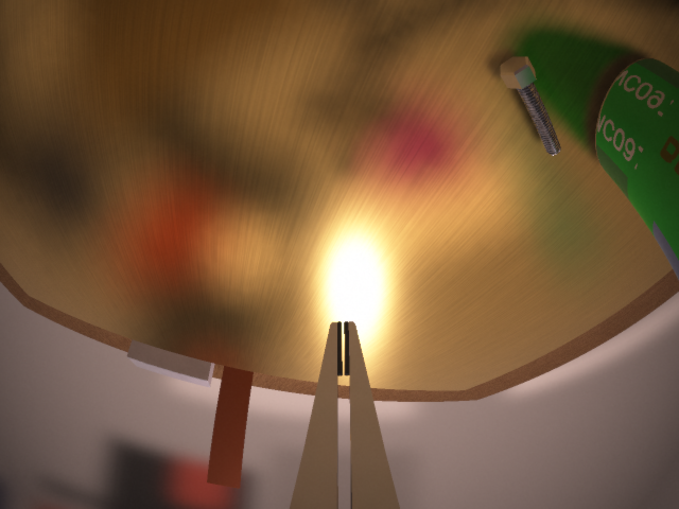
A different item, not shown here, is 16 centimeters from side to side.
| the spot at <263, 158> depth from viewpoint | 12.2 centimeters |
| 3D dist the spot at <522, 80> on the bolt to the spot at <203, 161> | 14 centimeters |
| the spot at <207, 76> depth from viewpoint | 9 centimeters |
